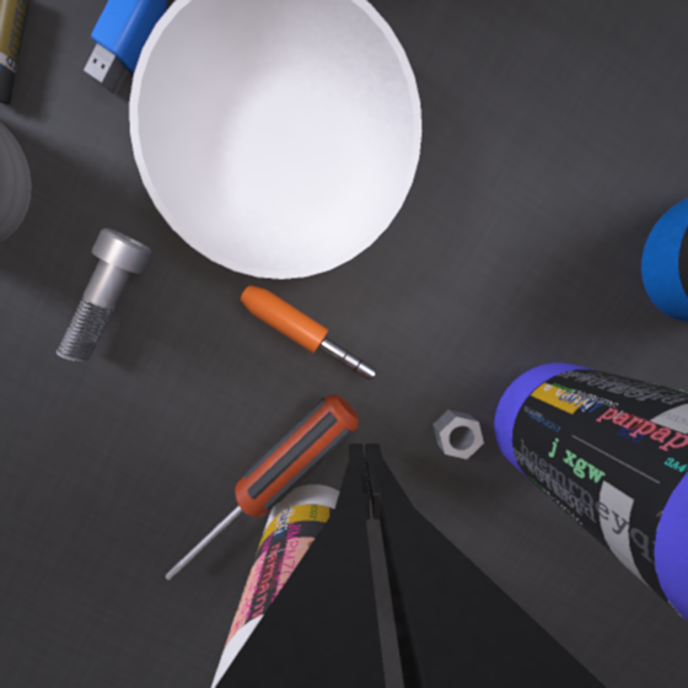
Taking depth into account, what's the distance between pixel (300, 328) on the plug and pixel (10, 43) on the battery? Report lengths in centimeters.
16.5

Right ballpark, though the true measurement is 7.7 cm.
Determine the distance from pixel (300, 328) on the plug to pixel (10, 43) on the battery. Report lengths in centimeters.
7.7

